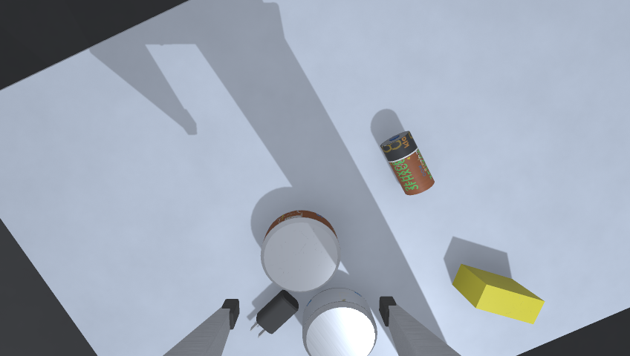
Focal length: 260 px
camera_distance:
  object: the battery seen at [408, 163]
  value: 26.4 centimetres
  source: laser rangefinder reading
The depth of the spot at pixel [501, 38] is 28 centimetres.
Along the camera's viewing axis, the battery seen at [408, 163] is 26.4 centimetres out.
